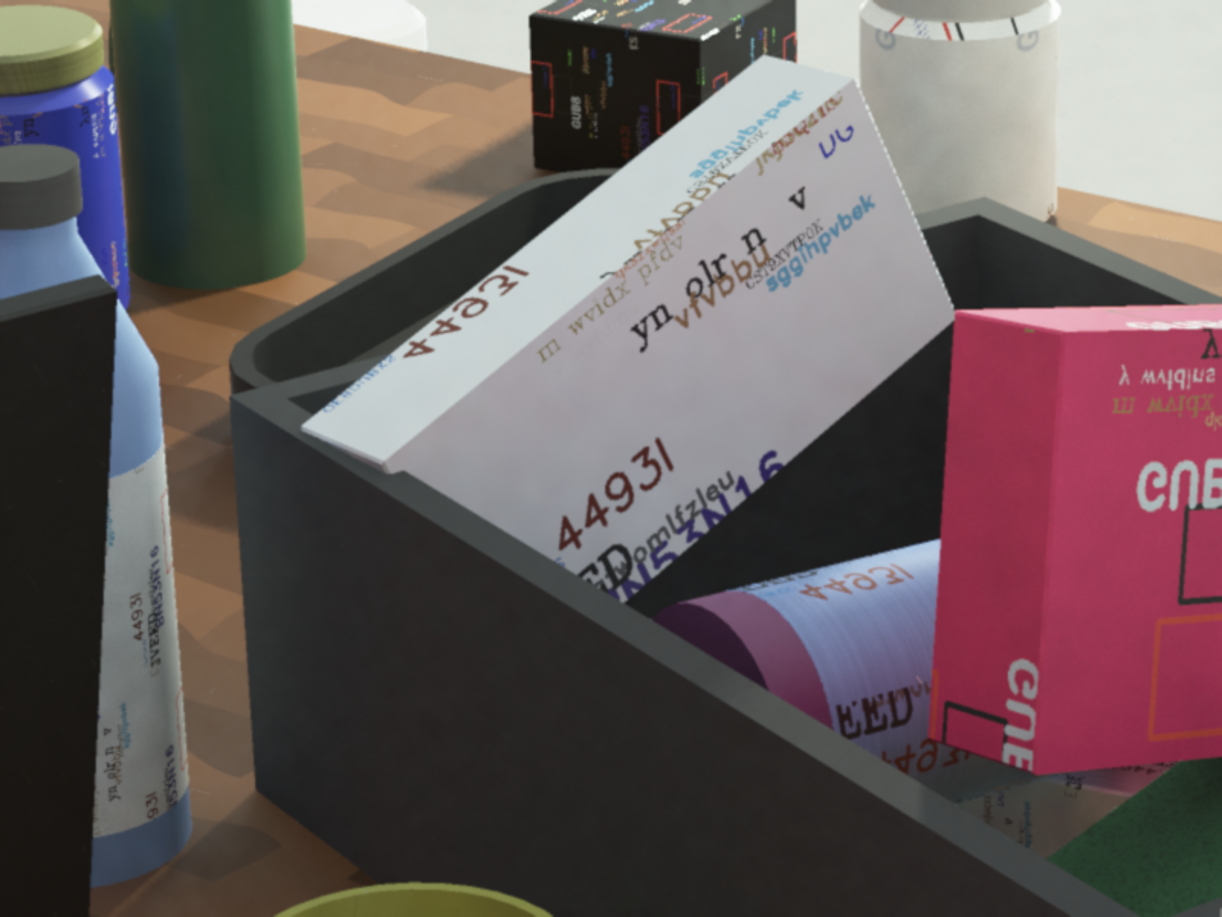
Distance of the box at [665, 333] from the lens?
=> 1.139 m.
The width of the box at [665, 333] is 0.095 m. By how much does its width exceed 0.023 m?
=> 0.072 m.
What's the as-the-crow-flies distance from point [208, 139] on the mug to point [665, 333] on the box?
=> 0.456 m.
